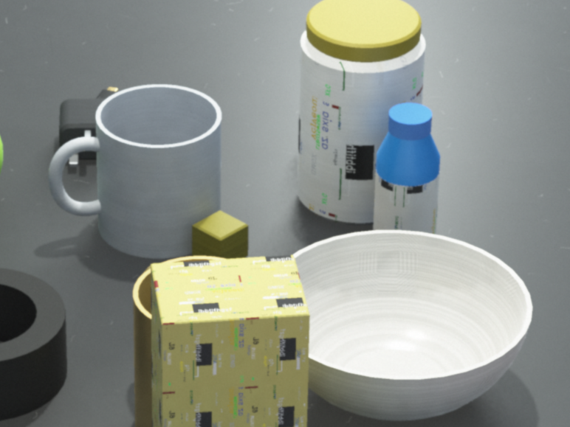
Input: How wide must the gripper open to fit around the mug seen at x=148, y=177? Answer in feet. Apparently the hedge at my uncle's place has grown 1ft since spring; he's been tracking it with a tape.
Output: About 0.4ft
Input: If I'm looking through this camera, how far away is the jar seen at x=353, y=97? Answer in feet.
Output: About 6.3ft
